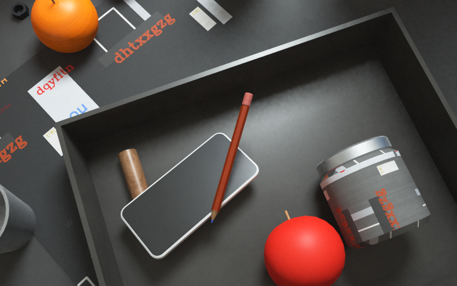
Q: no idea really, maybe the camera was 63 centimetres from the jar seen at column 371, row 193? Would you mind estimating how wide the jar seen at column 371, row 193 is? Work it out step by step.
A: Depth ≈ 44.2 cm
Opposite edges: (331, 210), (410, 174)
Apparent size = √((410 − 331)² + (210 − 174)²) = 87 px
Focal length ≈ 430 px
Real size = depth × apparent size / focal length = 44.2 × 87 / 430 = 8.9 cm
